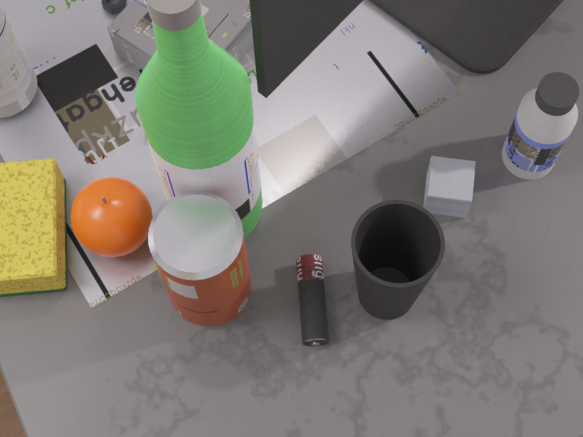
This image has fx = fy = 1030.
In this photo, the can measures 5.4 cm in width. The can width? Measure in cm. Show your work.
Physical span = 5.4 cm, as given
Answer: 5.4 cm
